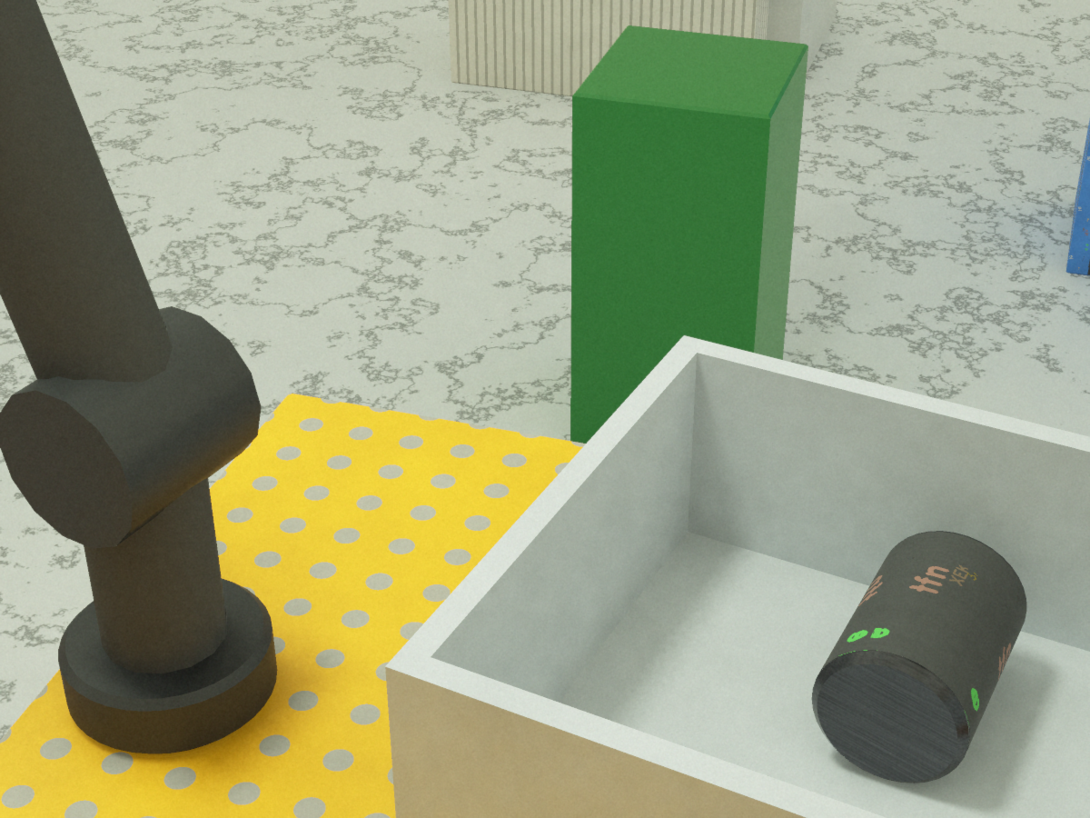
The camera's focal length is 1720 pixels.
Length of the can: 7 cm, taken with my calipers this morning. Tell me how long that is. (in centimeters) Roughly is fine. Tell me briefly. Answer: 7 cm, going by the figure you gave.
